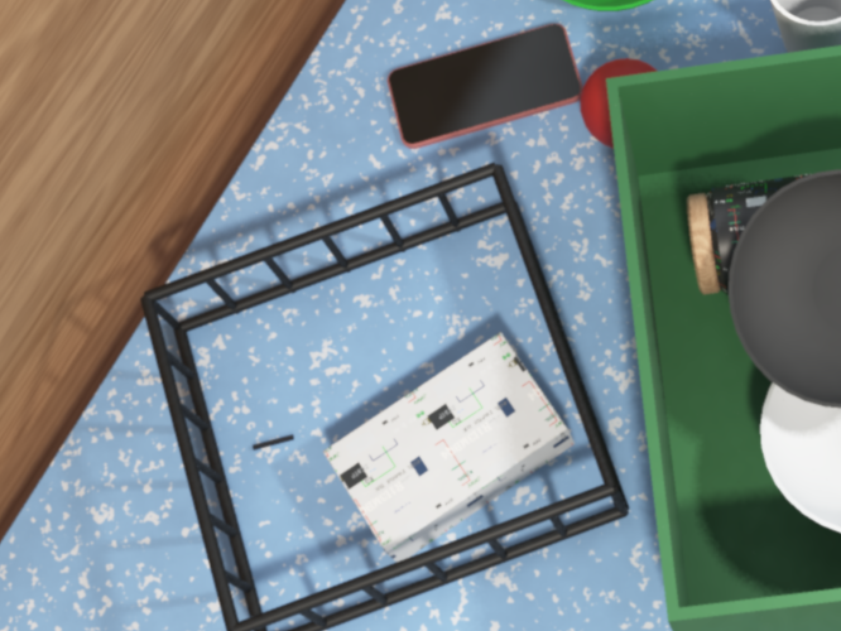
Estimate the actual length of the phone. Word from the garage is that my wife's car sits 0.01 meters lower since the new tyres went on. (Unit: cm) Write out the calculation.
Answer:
Distance from the camera ≈ 146.5 cm
Endpoints: (394, 112), (574, 60)
Apparent size = √((574 - 394)² + (112 - 60)²) = 187 px
Focal length ≈ 1720 px
Real size = distance from the camera · apparent size / focal length = 146.5 · 187 / 1720 = 15.9 cm
